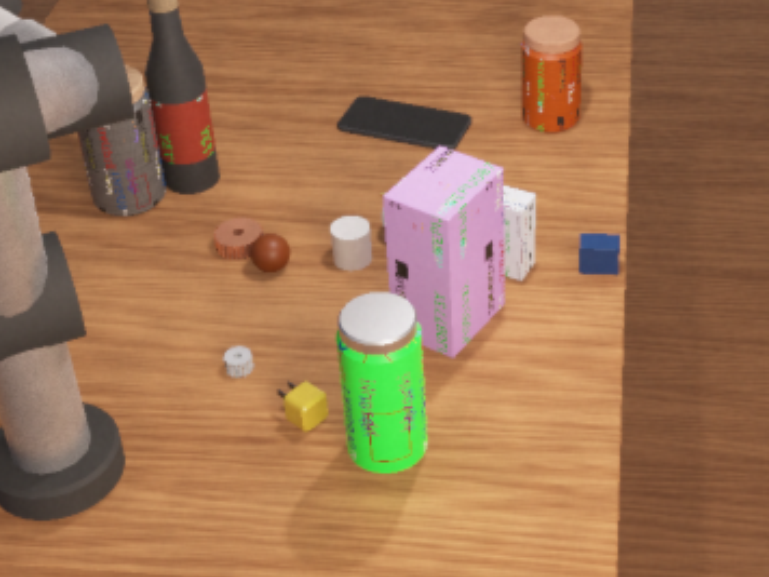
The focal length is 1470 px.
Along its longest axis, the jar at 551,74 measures 0.4 ft.
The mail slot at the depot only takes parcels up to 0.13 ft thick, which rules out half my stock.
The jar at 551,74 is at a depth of 5.3 ft.
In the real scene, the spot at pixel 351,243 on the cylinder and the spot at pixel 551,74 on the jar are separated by 1 ft, point to point.
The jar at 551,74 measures 0.2 ft across.
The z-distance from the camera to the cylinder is 4.8 ft.
